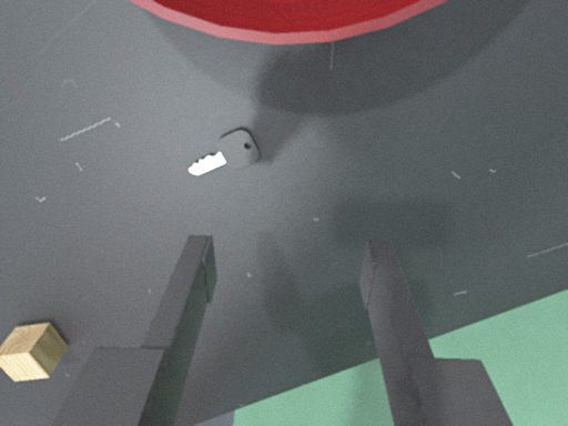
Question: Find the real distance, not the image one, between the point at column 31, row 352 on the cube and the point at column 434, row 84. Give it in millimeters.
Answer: 317

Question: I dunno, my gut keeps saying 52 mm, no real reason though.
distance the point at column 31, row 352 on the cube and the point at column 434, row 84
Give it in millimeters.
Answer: 317

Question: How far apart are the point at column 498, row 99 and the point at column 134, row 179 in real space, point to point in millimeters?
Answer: 206

